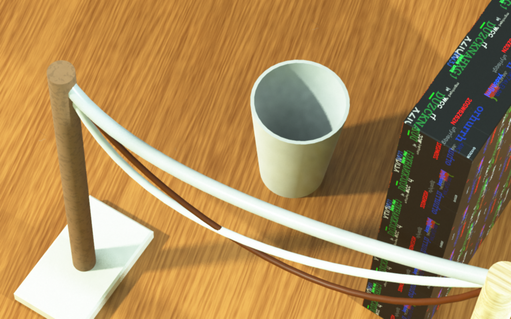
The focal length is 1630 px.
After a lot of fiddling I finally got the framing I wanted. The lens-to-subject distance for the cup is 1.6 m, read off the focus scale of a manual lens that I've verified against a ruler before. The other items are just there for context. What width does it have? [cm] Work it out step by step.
Distance = 160.0 cm (from the question)
Endpoints: (251, 111), (336, 143)
Size in pixels = sqrt((336 - 251)^2 + (143 - 111)^2) = 91 px
Actual size = distance * size in pixels / focal length = 160.0 * 91 / 1630 = 8.9 cm
